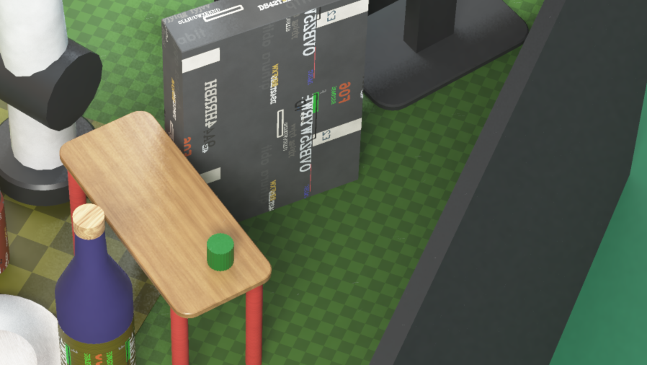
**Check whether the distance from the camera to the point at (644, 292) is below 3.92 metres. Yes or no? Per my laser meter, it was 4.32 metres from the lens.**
no

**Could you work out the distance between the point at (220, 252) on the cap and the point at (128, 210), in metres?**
Straight line: 0.15 metres.

